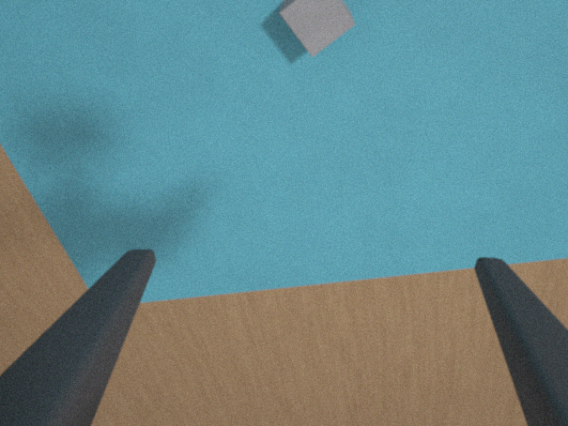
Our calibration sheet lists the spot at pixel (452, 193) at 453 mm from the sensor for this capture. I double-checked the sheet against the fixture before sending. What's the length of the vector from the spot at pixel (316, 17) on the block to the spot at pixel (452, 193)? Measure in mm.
231 mm
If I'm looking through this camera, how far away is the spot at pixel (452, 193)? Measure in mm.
453 mm
